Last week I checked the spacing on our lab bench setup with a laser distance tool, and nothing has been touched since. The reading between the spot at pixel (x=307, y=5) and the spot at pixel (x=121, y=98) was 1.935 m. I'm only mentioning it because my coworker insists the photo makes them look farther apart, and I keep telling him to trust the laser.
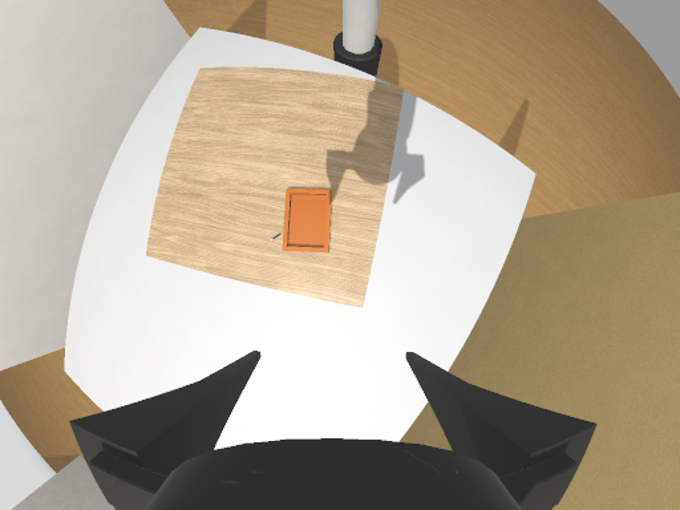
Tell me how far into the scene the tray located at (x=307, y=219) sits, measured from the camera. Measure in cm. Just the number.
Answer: 50.1
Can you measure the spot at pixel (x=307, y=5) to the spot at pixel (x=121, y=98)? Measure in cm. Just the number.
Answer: 193.5
